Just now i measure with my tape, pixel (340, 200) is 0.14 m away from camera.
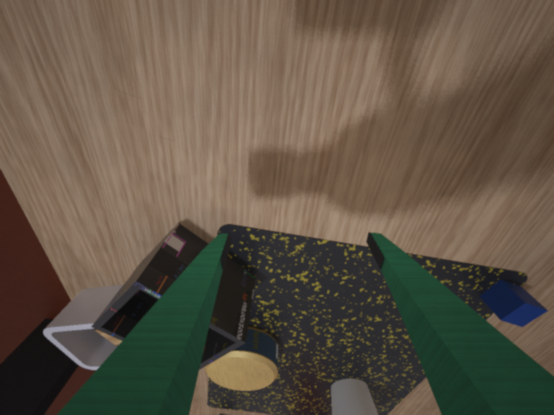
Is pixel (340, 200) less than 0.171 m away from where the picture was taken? yes
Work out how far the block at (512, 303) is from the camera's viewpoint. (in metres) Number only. 0.156
